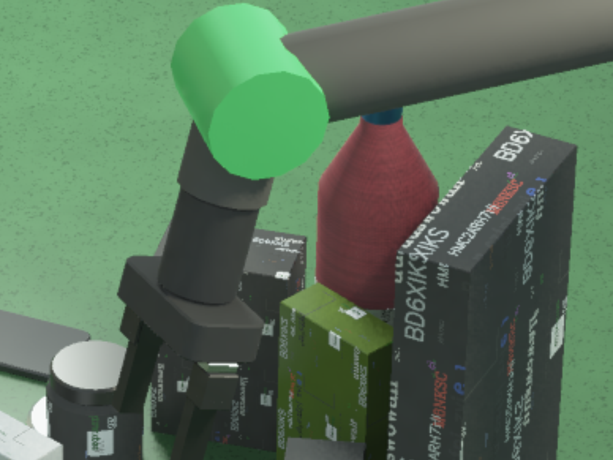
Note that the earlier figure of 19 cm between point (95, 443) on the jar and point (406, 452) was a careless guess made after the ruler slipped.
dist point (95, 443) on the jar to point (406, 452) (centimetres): 23
